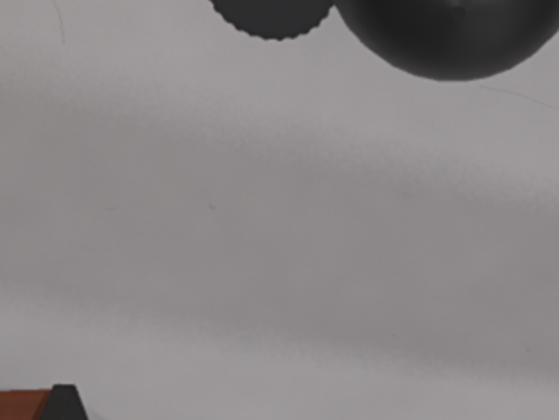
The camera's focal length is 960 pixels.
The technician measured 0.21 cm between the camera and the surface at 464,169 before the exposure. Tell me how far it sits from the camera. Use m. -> Roughly 0.208 m. The 0.21 cm figure must have the wrong number or unit.
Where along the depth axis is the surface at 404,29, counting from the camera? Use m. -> 0.142 m
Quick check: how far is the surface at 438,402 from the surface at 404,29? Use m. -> 0.147 m
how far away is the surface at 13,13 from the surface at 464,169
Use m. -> 0.096 m
